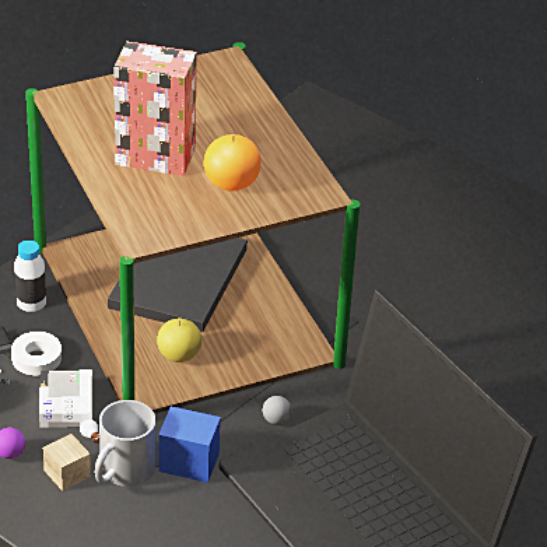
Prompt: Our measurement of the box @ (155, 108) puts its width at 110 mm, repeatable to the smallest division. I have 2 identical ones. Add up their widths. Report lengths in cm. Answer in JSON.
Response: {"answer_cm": 22}

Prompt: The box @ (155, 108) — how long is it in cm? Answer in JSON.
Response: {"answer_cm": 18}

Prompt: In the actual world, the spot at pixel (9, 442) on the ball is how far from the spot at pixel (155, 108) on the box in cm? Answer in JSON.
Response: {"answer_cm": 51}

